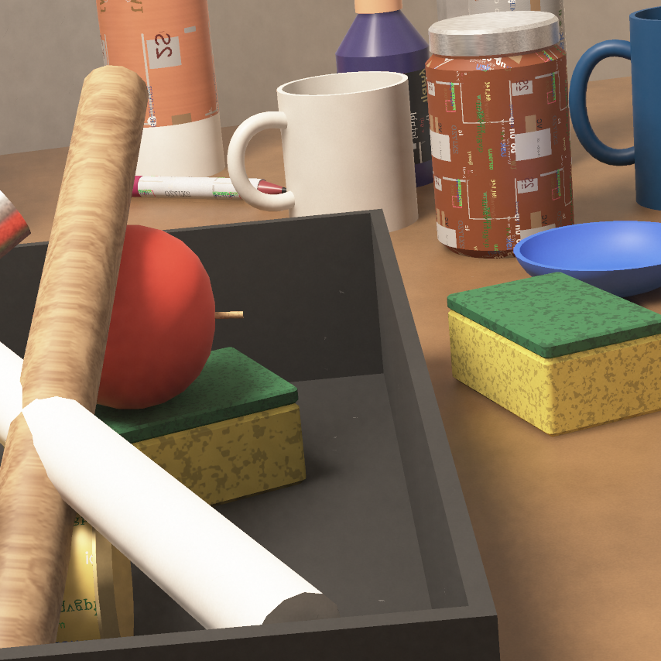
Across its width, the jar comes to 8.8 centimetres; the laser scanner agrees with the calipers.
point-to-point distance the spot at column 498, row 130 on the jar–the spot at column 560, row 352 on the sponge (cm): 31.3
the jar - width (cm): 8.8
